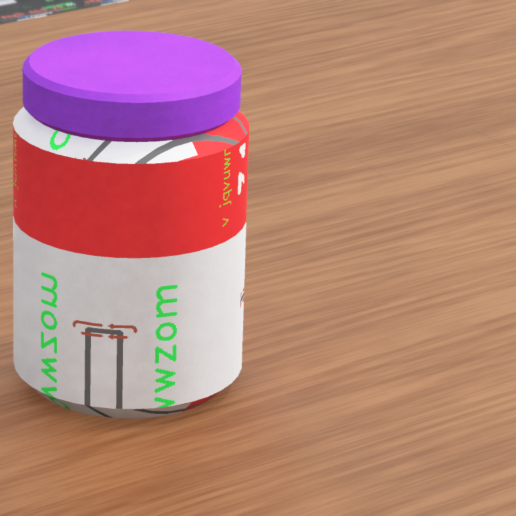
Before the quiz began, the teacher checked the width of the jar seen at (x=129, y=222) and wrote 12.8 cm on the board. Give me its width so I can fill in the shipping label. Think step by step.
Physical size = 12.8 cm (your figure)
Answer: 12.8 cm
